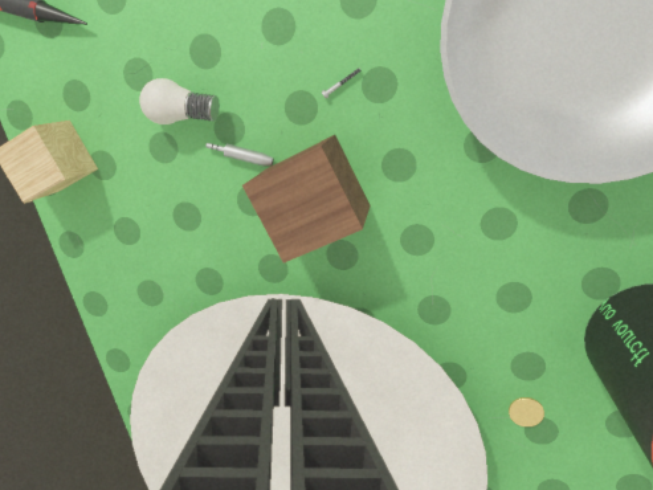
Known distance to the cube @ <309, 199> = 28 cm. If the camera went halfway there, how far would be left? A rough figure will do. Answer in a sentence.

That would be 14 cm.

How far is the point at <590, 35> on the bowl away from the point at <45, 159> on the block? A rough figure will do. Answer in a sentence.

The point at <590, 35> on the bowl and the point at <45, 159> on the block are 33 cm apart.

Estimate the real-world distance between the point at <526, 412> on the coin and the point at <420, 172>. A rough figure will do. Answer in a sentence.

The Euclidean distance from the point at <526, 412> on the coin to the point at <420, 172> measures 18 cm.

